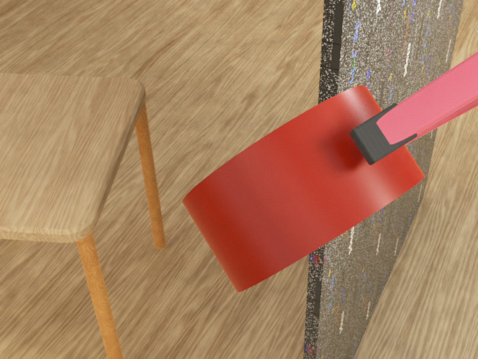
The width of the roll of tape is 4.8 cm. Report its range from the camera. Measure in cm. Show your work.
Physical span ~ 4.8 cm (your figure)
Edge pixels: (268, 133), (333, 238)
Span in pixels = sqrt((333 - 268)**2 + (238 - 133)**2) = 123 px
Focal length ~ 670 px
Distance = focal length * physical span / span in pixels = 670 * 4.8 / 123 = 26.1 cm
